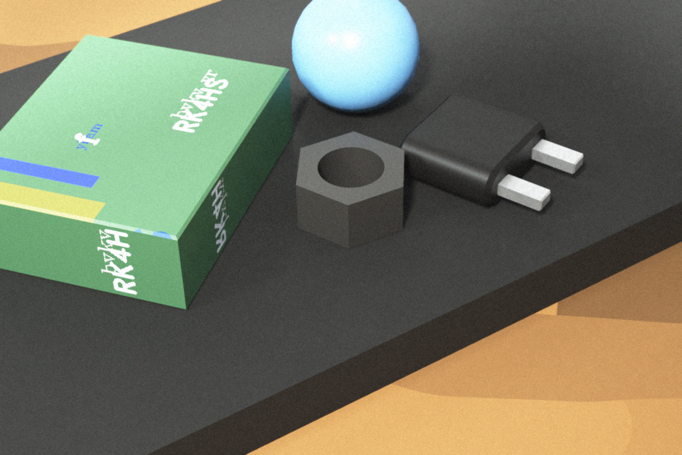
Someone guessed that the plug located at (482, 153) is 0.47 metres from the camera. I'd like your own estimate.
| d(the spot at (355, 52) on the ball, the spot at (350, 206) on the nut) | 0.061 metres |
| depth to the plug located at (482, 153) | 0.419 metres |
